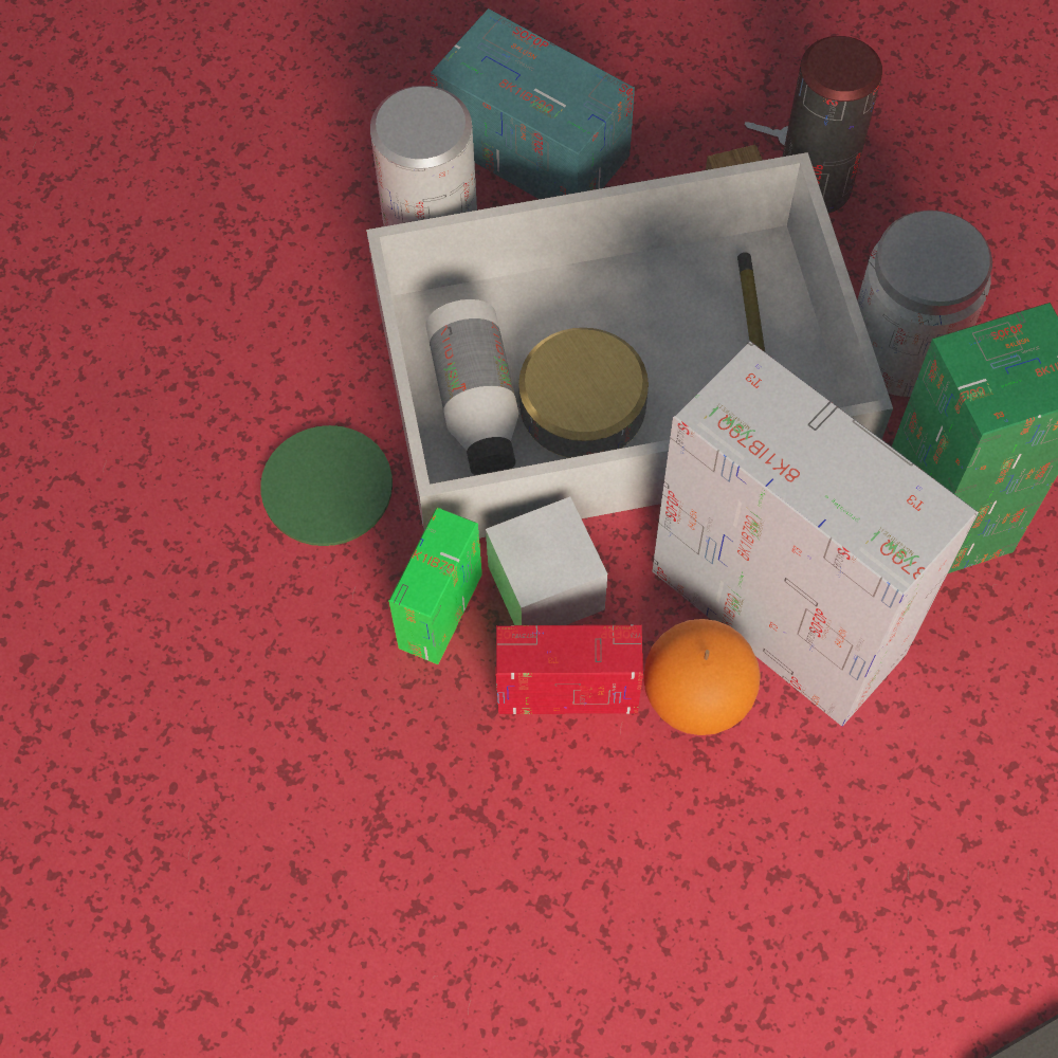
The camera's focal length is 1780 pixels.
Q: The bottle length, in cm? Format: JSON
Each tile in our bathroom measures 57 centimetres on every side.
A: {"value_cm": 11.8}
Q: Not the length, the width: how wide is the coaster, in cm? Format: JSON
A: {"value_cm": 8.6}
